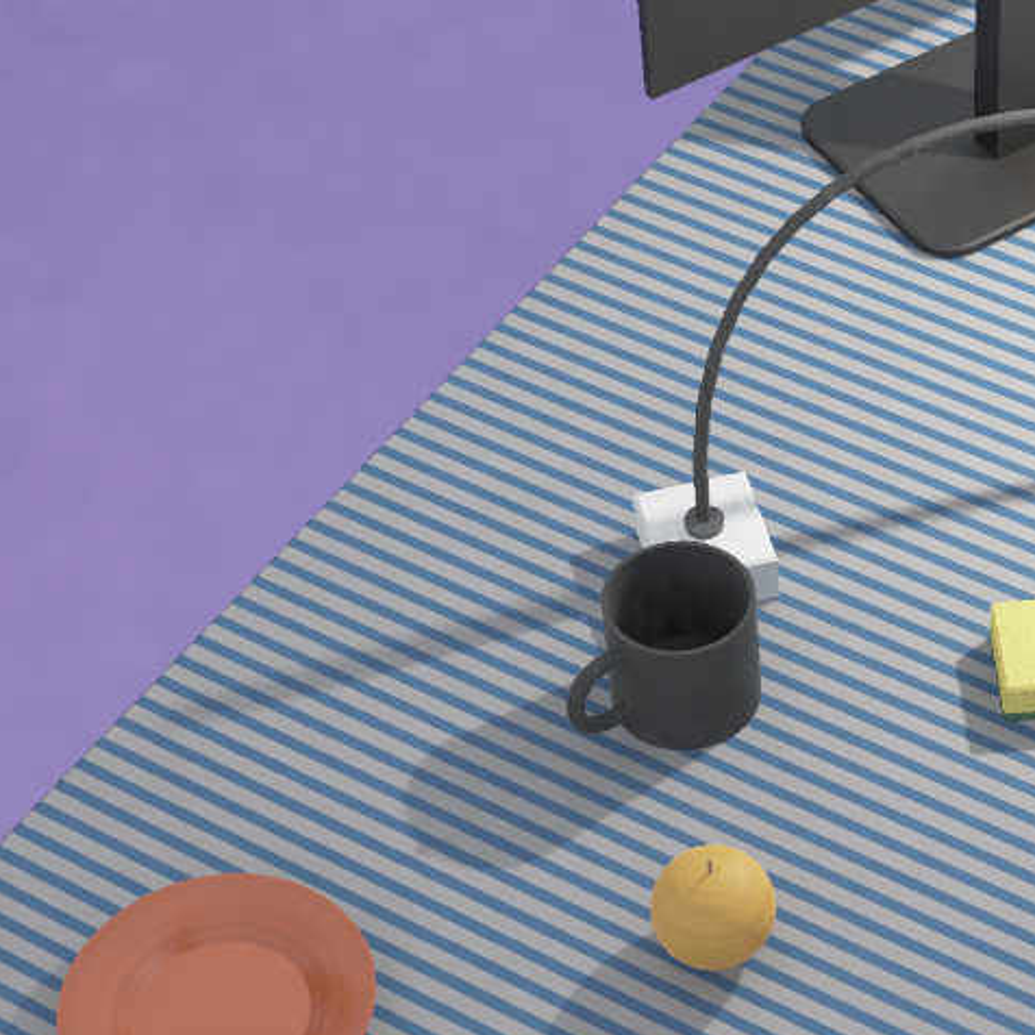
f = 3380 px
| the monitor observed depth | 7.1 feet |
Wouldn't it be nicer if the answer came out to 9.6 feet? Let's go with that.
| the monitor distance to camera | 7.1 feet |
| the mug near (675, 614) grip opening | 0.3 feet |
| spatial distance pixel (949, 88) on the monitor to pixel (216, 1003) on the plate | 2.6 feet |
